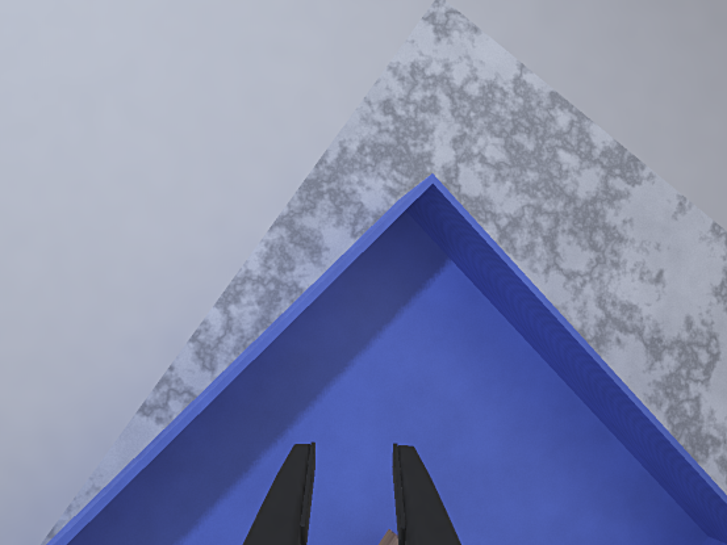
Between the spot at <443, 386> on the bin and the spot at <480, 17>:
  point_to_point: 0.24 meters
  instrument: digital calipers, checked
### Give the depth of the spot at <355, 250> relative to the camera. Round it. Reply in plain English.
Depth: 0.27 meters.

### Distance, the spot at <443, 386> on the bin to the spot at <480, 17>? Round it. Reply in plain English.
I get 0.24 meters.

